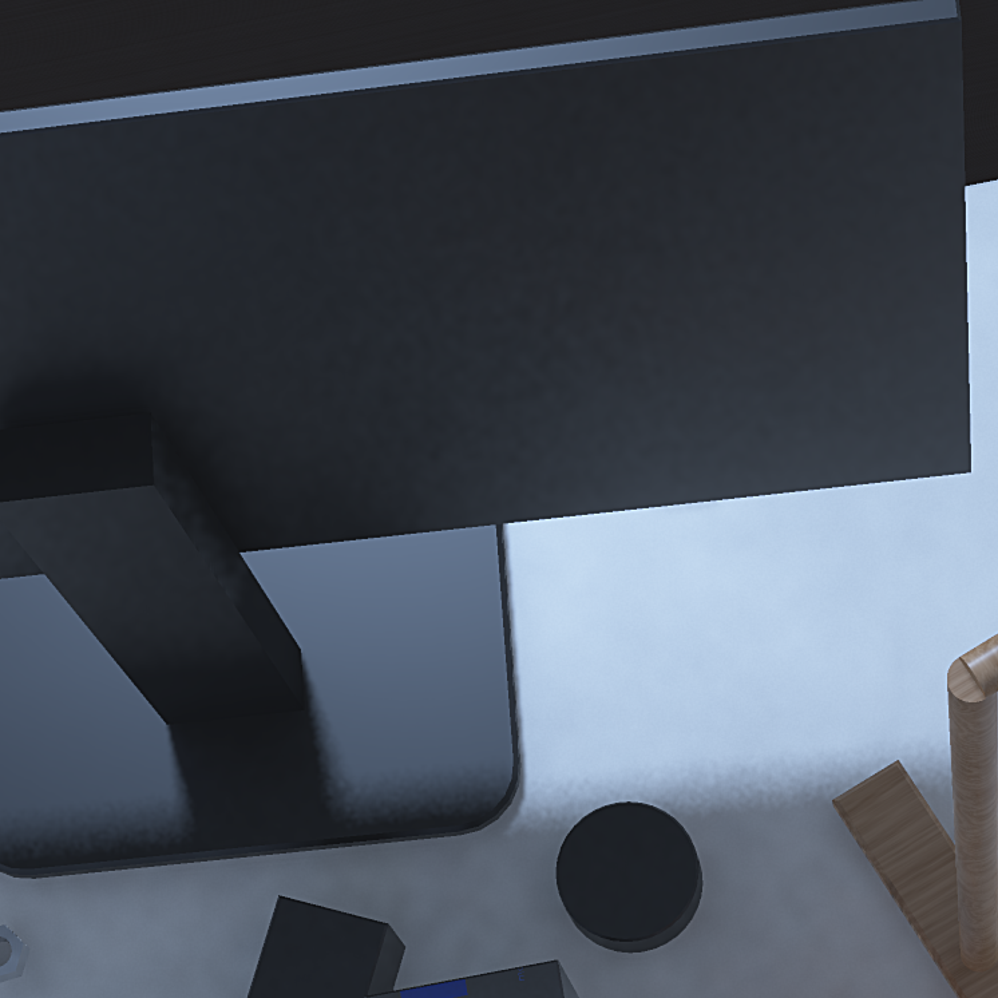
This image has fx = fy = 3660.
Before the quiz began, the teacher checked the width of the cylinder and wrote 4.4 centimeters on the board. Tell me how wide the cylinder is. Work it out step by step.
Physical size ≈ 4.4 cm (your figure)
There's nothing to calculate: the width is 4.4 cm.
